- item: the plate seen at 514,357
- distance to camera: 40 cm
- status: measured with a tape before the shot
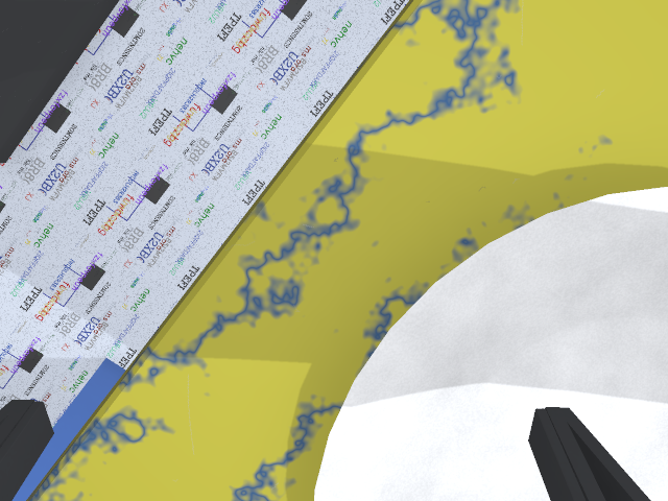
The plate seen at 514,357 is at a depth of 40 cm.
